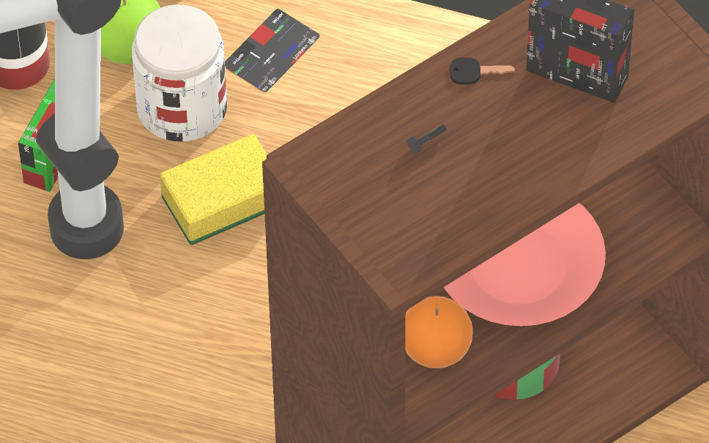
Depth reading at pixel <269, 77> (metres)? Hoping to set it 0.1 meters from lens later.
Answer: 3.7
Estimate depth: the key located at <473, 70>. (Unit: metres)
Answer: 3.14
